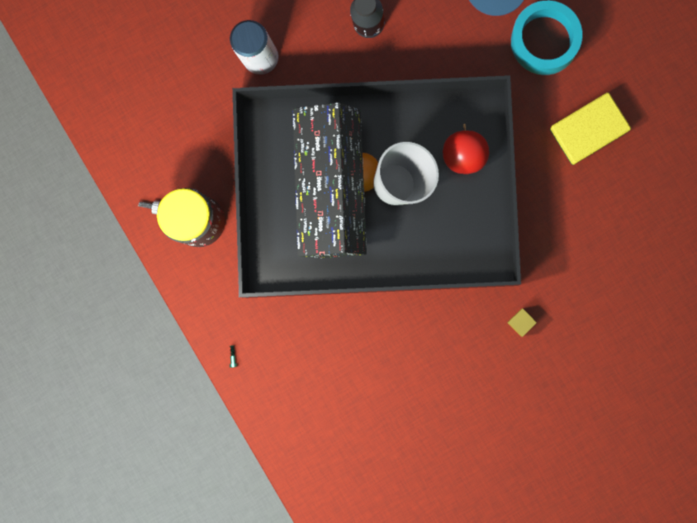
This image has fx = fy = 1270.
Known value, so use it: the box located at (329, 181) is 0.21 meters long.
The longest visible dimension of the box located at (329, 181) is 0.21 meters.
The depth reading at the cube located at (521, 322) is 1.81 meters.
